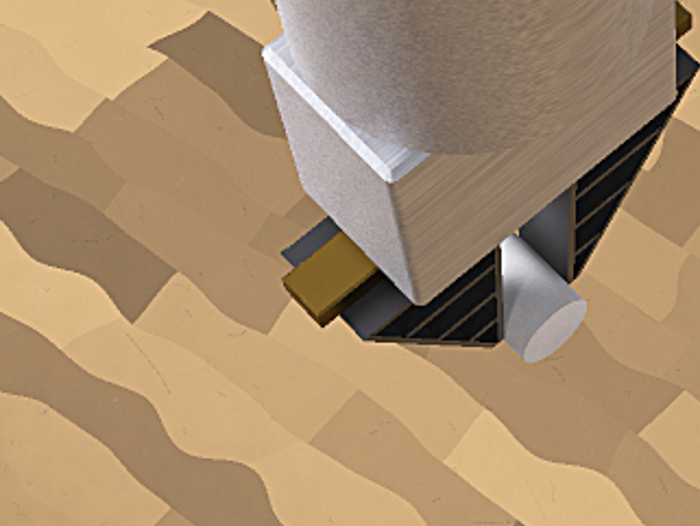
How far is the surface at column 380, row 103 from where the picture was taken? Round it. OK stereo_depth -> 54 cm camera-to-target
54 cm from the camera.

